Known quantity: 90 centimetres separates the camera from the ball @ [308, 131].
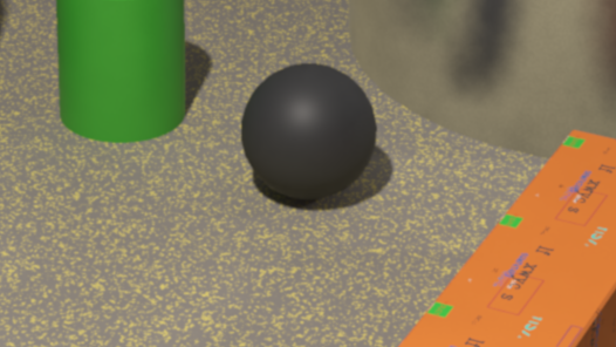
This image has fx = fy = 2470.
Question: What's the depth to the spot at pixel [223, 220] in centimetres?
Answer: That's 91.7 cm.

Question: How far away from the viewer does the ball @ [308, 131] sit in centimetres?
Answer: According to the information above, 90 cm.

